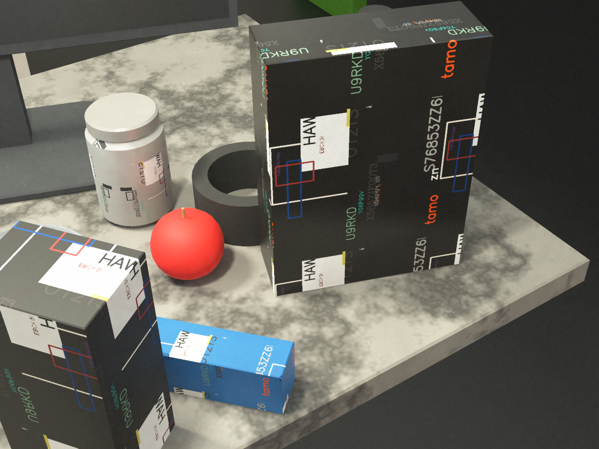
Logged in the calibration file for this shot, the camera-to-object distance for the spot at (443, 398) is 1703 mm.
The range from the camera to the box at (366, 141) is 641 mm.
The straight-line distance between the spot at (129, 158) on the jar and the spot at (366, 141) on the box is 230 mm.
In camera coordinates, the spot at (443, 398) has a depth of 1703 mm.
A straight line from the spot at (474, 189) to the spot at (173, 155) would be 323 mm long.
